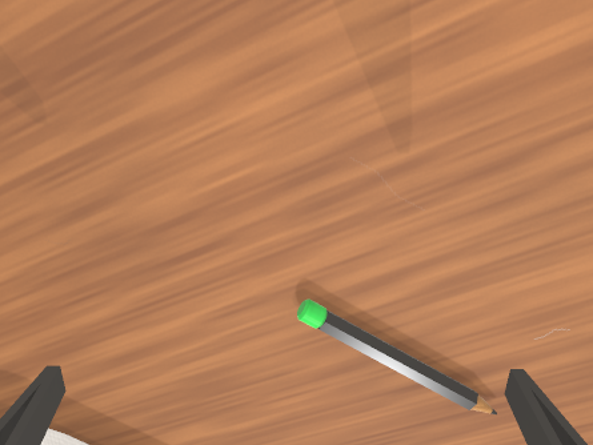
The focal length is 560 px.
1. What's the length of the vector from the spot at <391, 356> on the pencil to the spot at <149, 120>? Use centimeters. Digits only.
11.3
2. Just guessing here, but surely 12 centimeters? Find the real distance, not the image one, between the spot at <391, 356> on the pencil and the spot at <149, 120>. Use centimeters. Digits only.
11.3
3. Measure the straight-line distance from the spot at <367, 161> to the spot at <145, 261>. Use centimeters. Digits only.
8.3
